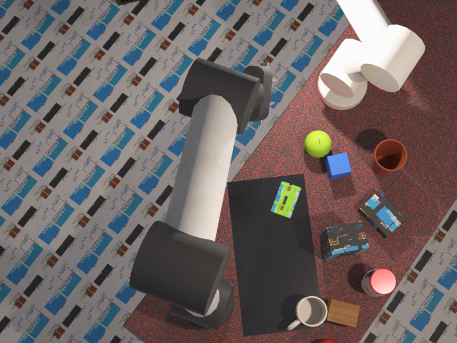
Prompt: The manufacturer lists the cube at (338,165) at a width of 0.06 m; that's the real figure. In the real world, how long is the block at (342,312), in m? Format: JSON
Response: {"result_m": 0.08}

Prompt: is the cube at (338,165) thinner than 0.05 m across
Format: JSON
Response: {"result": false}

